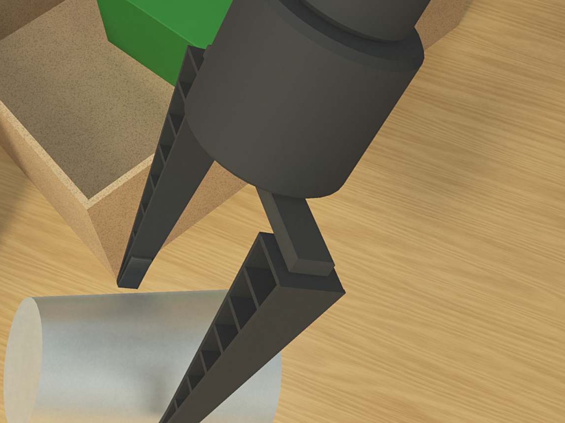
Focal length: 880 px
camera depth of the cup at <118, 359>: 33.8 cm.
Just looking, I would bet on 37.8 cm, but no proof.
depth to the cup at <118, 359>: 33.8 cm.
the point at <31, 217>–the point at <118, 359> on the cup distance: 39.3 cm.
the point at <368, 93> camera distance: 25.9 cm.
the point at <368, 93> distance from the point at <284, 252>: 5.4 cm.
